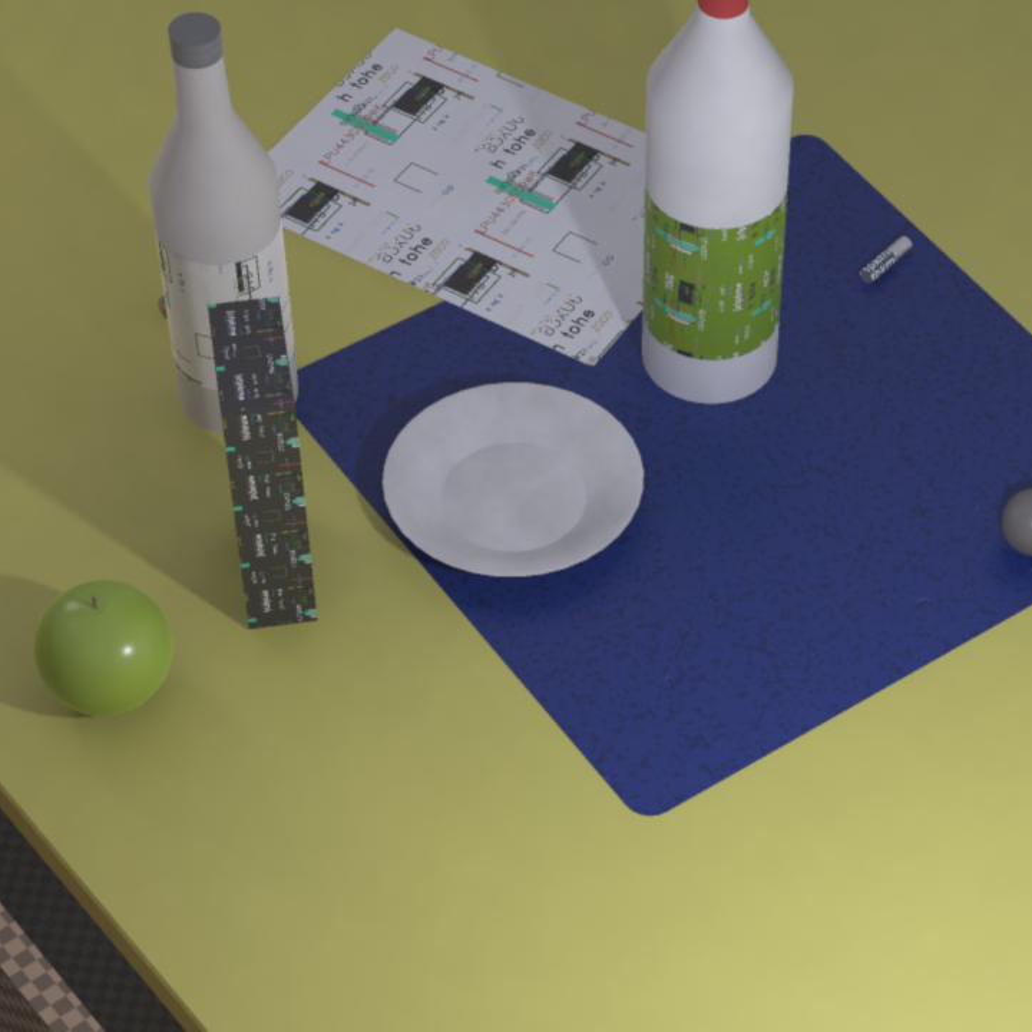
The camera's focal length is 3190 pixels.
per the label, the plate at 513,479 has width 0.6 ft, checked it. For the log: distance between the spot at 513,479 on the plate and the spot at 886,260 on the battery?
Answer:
1.2 ft
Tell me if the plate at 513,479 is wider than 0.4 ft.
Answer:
yes
